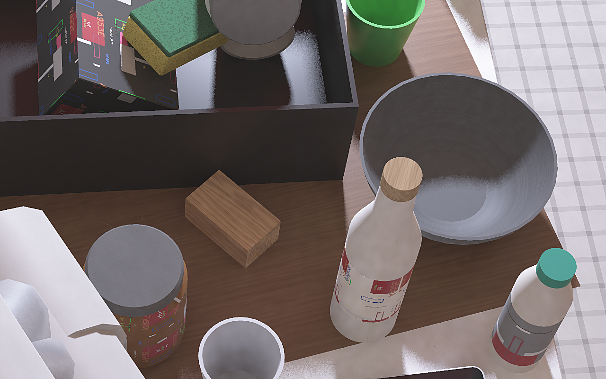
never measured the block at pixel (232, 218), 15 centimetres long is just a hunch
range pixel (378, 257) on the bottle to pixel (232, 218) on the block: 19 centimetres
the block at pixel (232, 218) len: 8 centimetres
